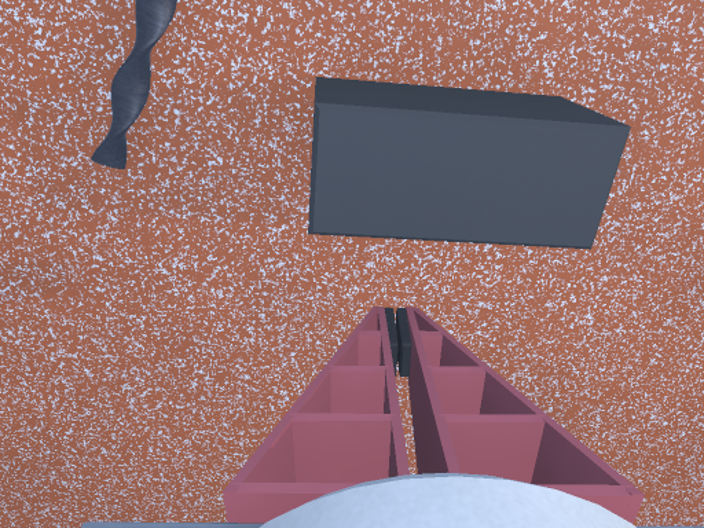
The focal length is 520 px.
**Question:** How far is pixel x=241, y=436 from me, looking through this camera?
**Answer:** Approximately 0.23 metres.

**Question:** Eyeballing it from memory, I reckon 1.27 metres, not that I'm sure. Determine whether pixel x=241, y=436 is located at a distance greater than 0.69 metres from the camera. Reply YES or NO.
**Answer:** NO.

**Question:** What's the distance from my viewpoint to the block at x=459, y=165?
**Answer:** Approximately 0.13 metres.

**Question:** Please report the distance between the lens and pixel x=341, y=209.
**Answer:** Approximately 0.13 metres.

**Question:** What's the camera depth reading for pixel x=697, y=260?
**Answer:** Approximately 0.2 metres.

